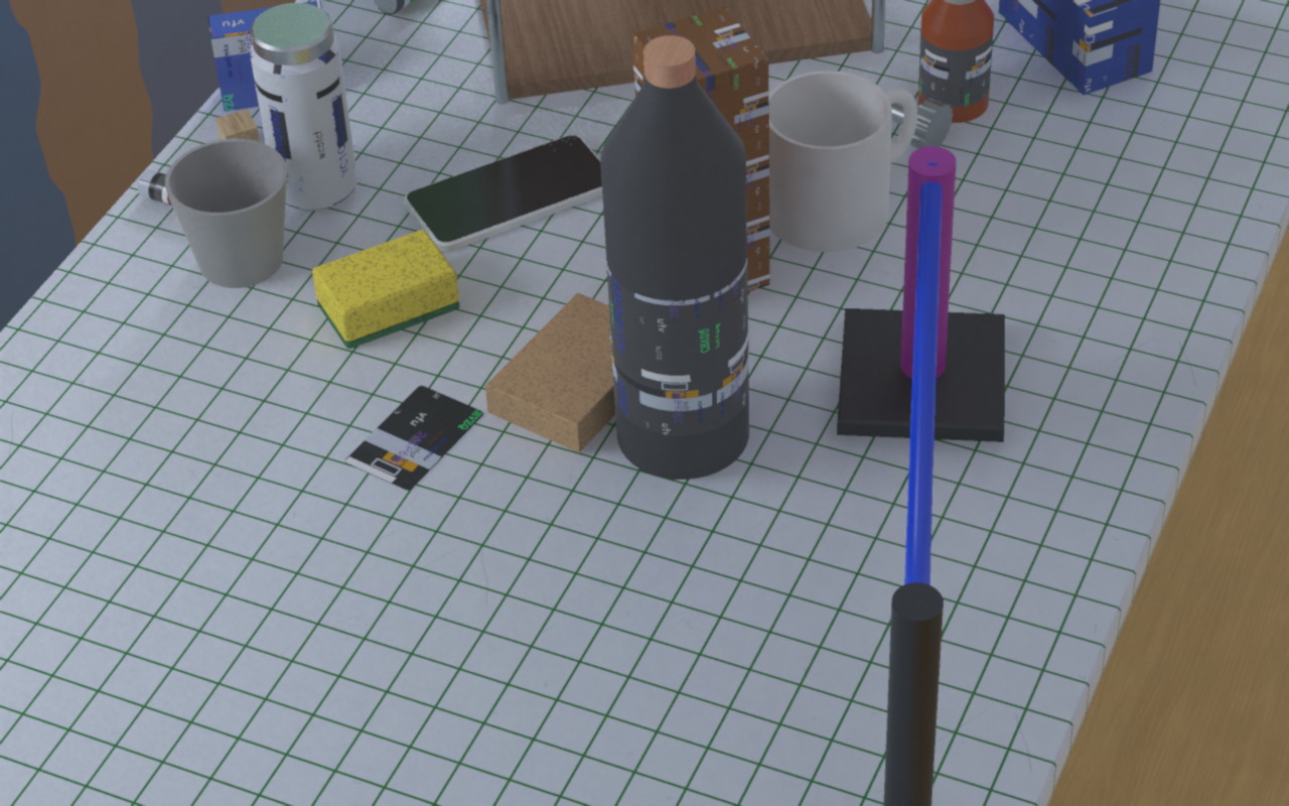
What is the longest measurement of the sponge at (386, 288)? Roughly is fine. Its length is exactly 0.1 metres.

0.1 metres

